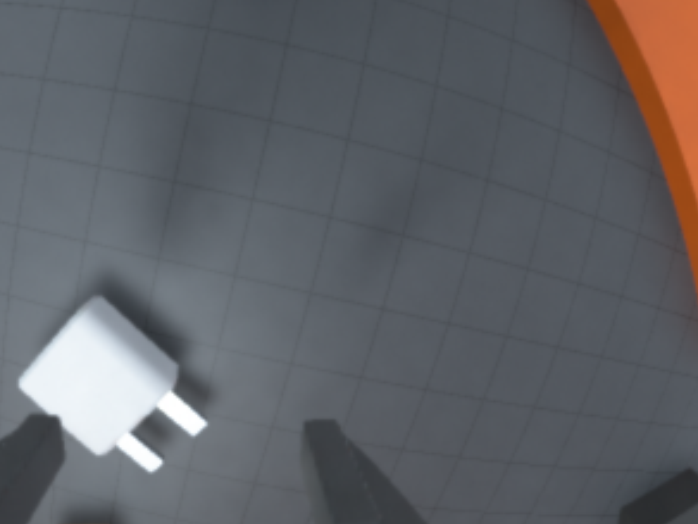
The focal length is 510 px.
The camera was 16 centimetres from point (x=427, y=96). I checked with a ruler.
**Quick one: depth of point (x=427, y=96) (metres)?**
0.16 metres

